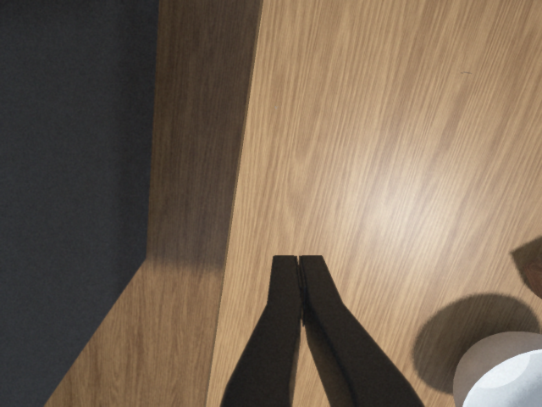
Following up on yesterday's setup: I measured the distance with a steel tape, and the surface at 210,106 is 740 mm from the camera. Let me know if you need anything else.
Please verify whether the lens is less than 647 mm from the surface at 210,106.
no
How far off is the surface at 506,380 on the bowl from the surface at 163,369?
approximately 949 mm
